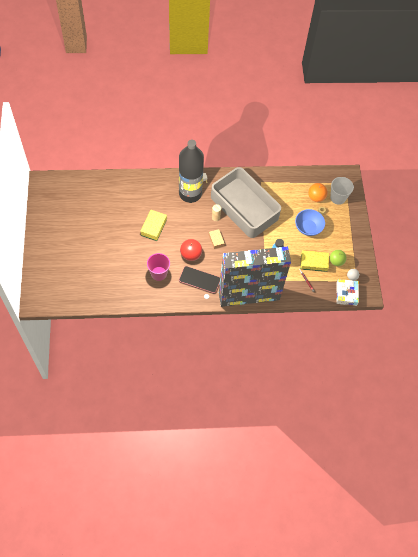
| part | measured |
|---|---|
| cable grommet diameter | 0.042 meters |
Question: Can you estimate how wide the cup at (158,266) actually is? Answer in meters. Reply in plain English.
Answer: Approximately 0.08 meters.

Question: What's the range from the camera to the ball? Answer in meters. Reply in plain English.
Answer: Roughly 2.59 meters.

